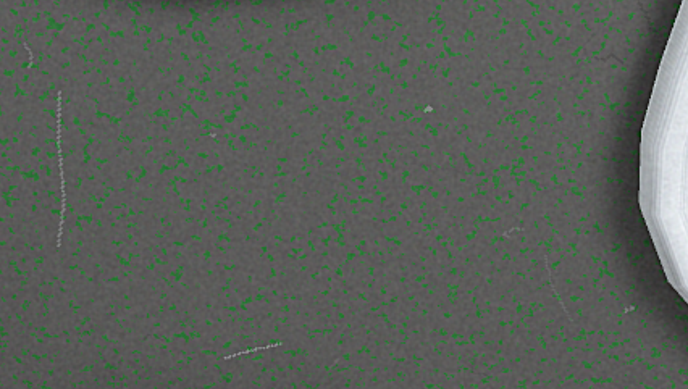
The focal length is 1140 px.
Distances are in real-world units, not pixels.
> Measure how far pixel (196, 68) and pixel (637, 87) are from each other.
about 5.5 cm
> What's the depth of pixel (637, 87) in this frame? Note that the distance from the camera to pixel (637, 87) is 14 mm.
14 mm can't be right. It looks like about 13.9 cm.
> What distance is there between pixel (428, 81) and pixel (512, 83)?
about 1.1 cm
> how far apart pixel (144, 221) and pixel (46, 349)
about 2.9 cm
